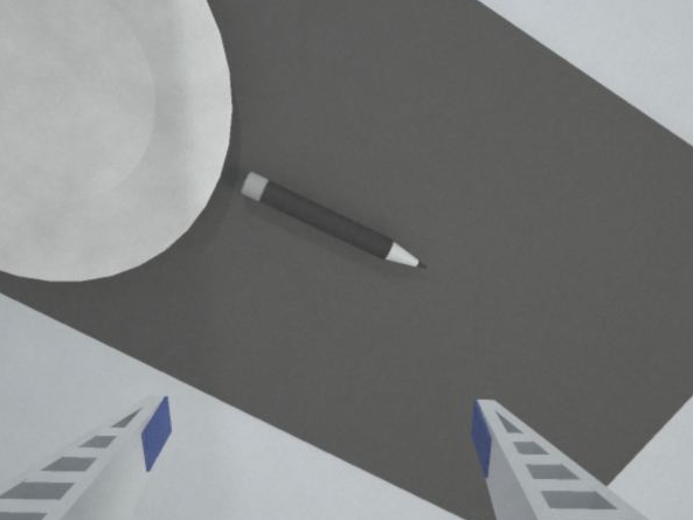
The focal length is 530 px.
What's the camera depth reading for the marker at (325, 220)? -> 13.5 inches.
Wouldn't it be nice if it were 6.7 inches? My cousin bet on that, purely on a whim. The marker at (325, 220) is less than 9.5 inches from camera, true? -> Nope.
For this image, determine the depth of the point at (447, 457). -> 16.6 inches.
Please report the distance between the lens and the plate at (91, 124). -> 13.2 inches.
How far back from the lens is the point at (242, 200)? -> 14 inches.
